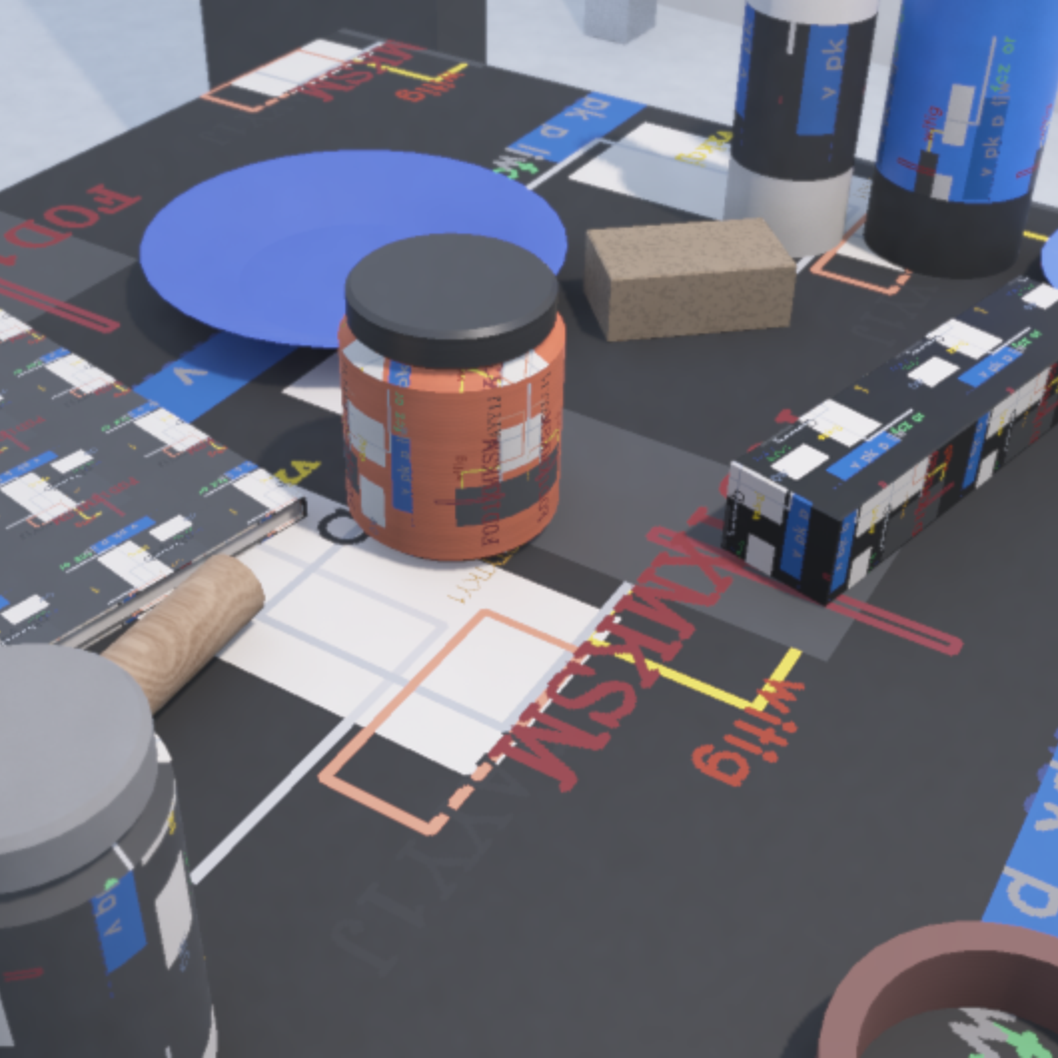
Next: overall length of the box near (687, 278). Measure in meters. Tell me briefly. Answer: About 0.093 m, I think.
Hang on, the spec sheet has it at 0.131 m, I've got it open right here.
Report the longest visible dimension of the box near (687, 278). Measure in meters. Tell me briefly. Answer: 0.131 m.
